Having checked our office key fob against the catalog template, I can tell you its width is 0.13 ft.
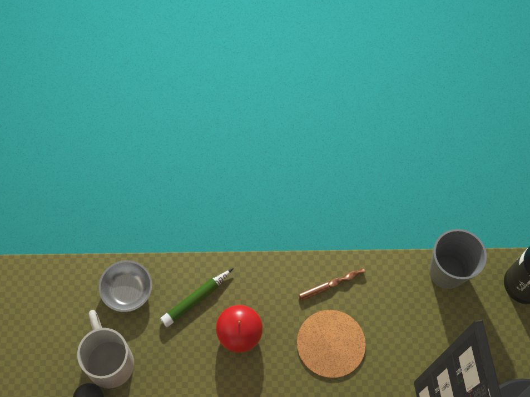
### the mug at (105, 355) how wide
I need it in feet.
0.3

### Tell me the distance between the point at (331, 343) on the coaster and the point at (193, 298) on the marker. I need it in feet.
0.7

